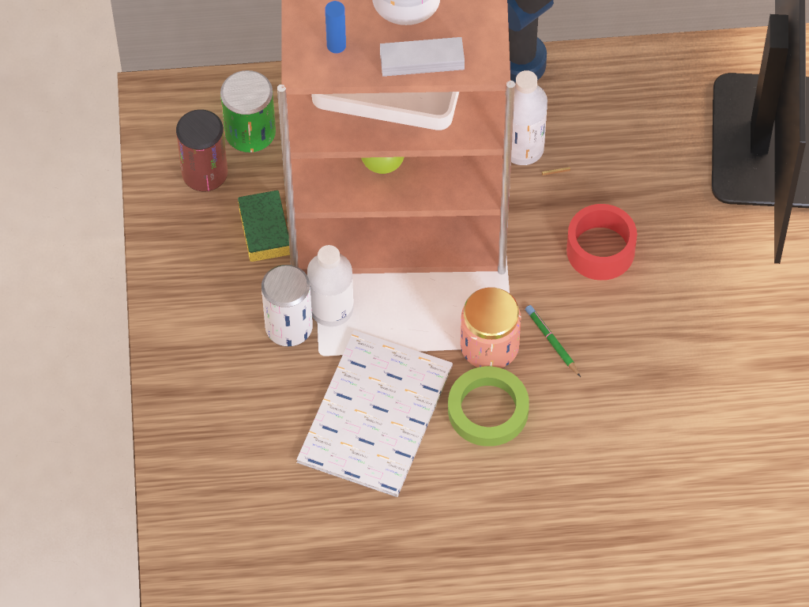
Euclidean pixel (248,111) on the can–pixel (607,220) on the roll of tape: 0.53 m
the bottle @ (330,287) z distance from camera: 4.04 m
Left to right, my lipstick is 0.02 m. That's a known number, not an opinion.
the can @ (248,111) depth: 4.17 m
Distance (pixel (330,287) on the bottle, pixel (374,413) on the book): 0.18 m
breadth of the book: 0.15 m
